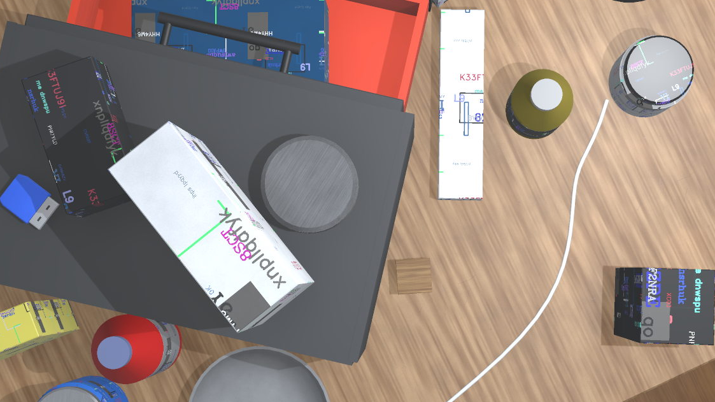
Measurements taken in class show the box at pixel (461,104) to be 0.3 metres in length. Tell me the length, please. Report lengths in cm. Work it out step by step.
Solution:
Actual size ≈ 30.0 cm (from the question)
Answer: 30.0 cm
